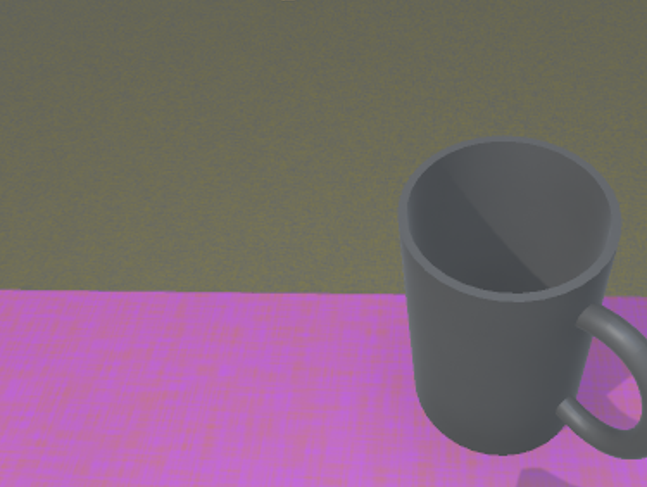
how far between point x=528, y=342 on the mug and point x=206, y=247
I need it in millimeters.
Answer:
1367 mm
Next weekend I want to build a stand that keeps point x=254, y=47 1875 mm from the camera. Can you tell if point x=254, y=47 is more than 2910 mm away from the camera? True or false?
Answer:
False
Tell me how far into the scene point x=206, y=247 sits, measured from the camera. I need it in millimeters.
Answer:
1538 mm
